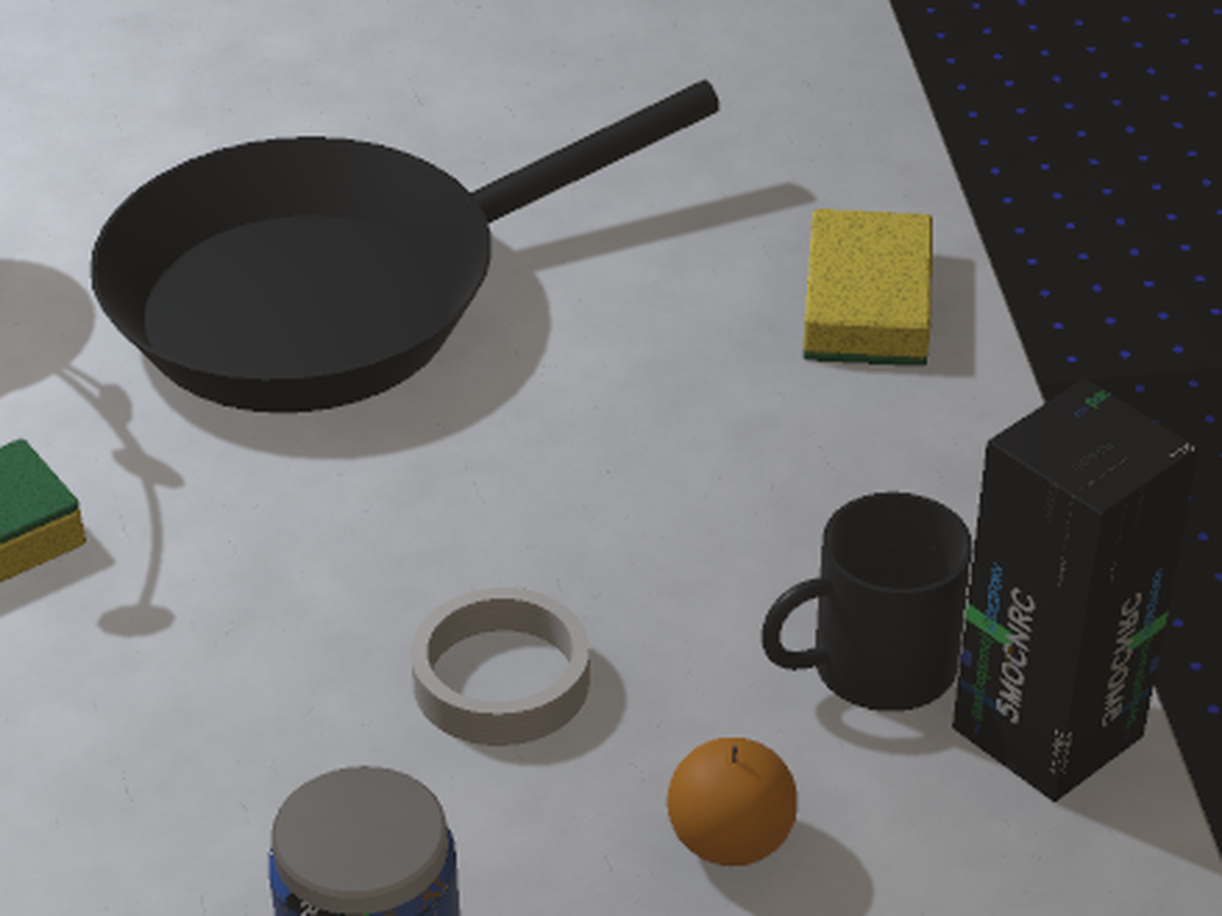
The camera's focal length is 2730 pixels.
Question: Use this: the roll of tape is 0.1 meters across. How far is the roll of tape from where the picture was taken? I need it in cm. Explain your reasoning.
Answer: Physical span = 10.0 cm (given)
Endpoints: (413, 666), (588, 666)
Span in the image = 588 - 413 = 175 px
Distance from the camera = focal length * physical span / span in the image = 2730 * 10.0 / 175 = 156.0 cm
